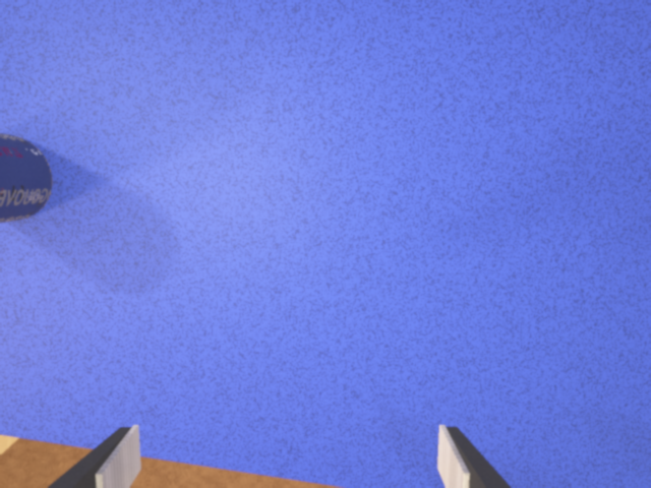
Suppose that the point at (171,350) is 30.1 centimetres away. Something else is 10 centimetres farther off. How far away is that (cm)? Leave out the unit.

40.1

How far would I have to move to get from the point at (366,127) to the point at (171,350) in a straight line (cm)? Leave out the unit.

19.7

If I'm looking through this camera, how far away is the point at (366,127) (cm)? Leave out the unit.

28.5

